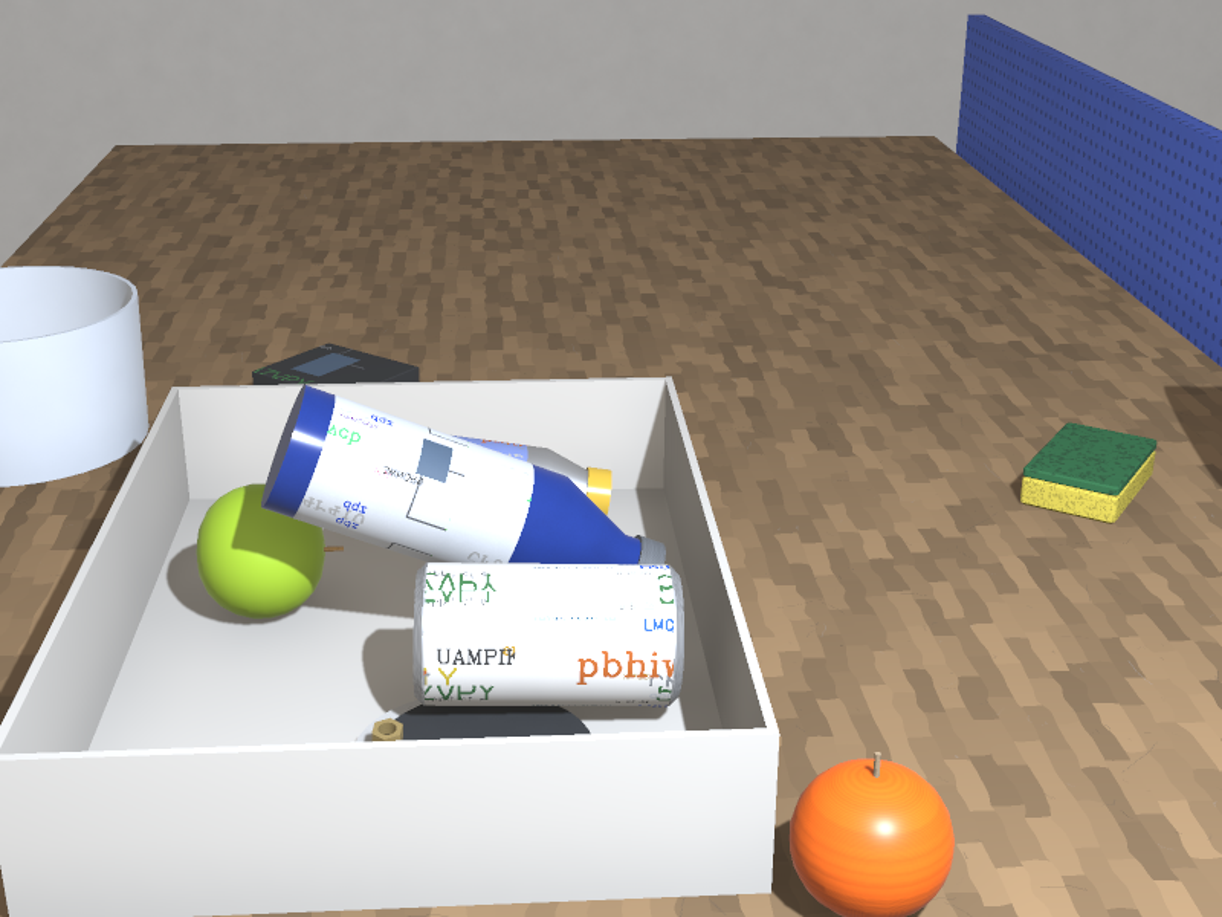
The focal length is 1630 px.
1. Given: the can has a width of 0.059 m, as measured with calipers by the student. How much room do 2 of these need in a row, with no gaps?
0.118 m.
